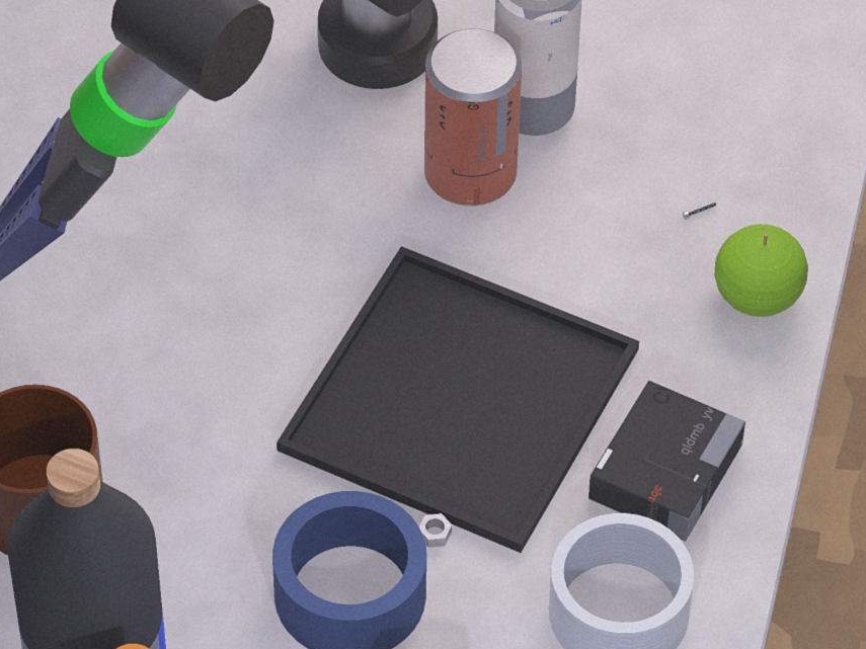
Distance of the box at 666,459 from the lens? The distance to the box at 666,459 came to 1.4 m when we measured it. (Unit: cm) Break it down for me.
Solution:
Distance from the camera = 140.0 cm, as given
Answer: 140.0 cm
